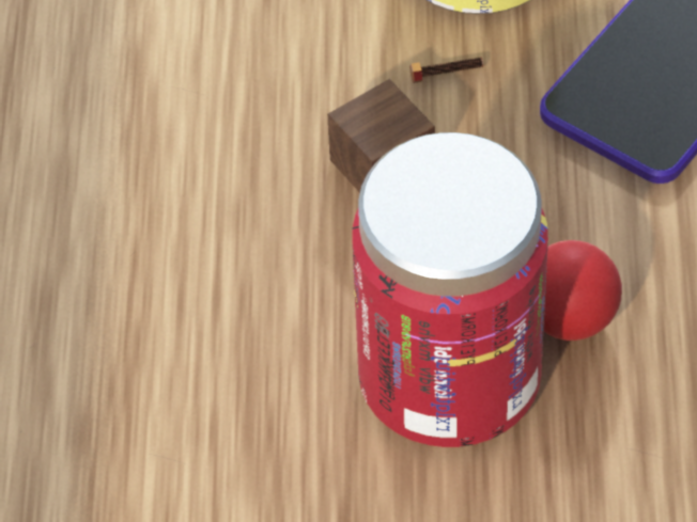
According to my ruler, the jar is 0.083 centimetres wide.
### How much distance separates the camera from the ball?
106.8 centimetres

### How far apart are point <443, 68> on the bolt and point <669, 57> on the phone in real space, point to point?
9.7 centimetres

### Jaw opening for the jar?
I think there's been a mix-up: it looks like 7 centimetres, not 0.083 centimetres.

